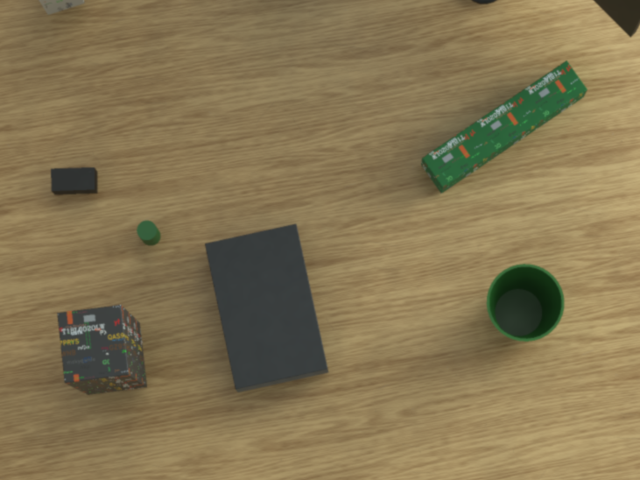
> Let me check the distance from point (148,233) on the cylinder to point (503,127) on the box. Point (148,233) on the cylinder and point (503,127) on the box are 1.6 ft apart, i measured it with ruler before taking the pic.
1.6 ft
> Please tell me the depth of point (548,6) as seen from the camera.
9.7 ft
